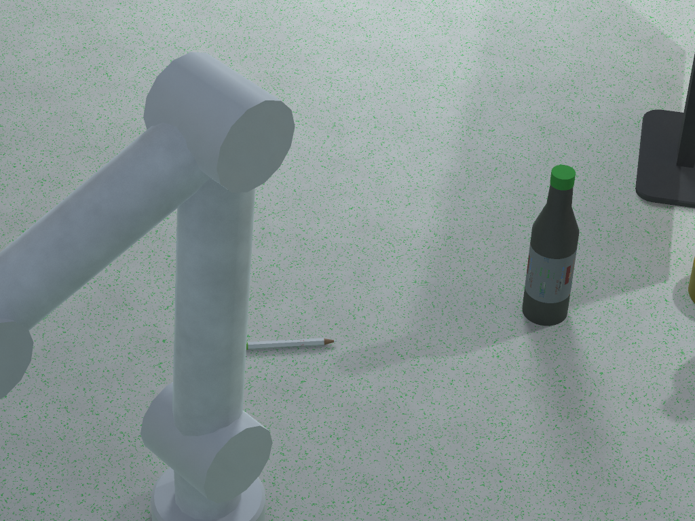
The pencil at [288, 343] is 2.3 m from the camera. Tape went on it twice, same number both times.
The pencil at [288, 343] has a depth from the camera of 2.3 m.
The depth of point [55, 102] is 2.7 m.
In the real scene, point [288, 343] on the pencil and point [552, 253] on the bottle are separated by 0.35 m, point to point.
